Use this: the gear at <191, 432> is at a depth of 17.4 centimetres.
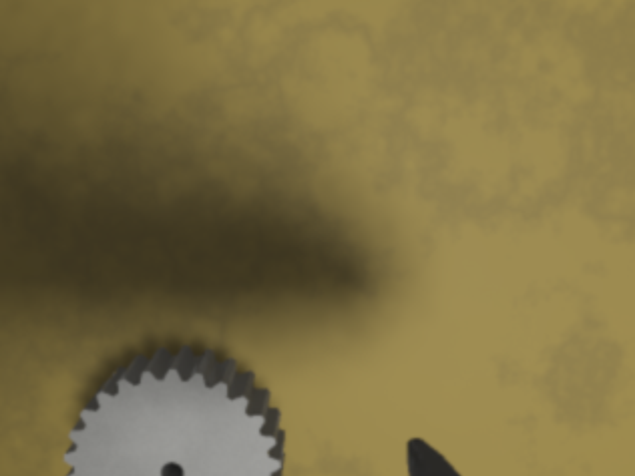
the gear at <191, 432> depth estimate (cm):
17.4
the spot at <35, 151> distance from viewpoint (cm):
17.8
